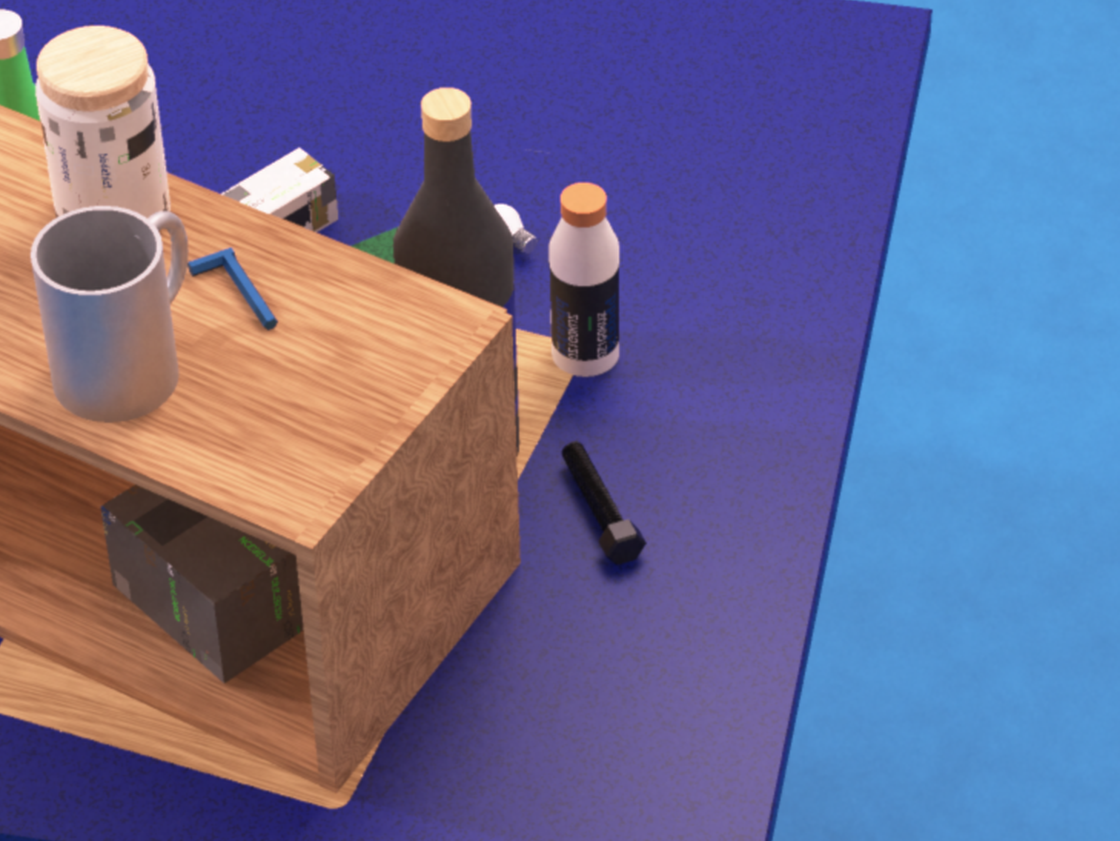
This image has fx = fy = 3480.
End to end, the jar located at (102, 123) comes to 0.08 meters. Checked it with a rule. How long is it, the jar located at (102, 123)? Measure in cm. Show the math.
Real size = 8.0 cm (given)
There's nothing to calculate: the length is 8.0 cm.
